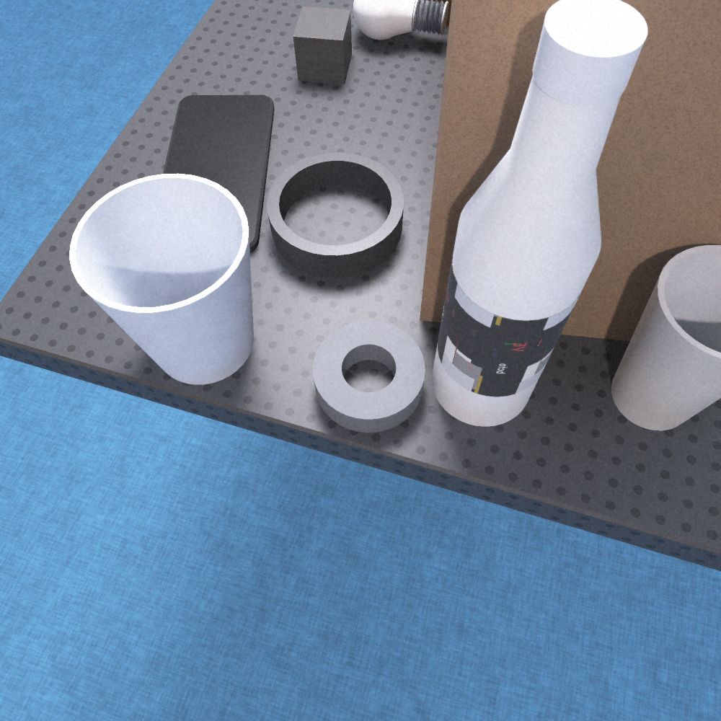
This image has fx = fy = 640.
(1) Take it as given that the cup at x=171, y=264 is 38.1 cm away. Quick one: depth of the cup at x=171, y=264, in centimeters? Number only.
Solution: 38.1
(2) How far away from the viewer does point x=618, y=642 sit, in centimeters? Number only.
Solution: 103.9
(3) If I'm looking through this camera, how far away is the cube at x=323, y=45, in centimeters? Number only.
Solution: 48.9
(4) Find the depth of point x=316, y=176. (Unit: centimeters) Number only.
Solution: 45.2
